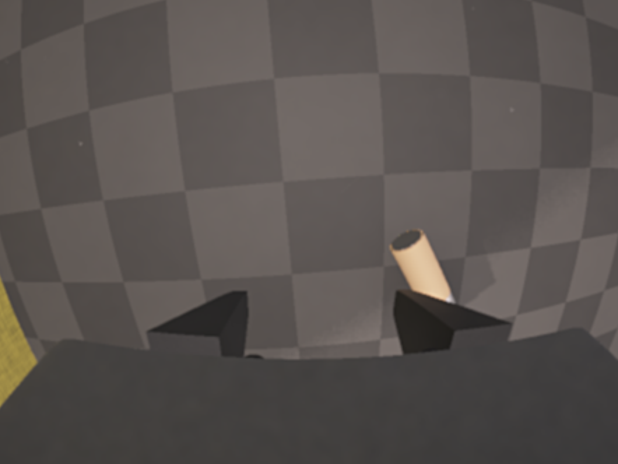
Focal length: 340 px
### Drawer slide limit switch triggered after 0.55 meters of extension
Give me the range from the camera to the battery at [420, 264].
roughly 0.123 meters

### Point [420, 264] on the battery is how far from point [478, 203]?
roughly 0.04 meters

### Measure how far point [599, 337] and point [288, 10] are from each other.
roughly 0.27 meters

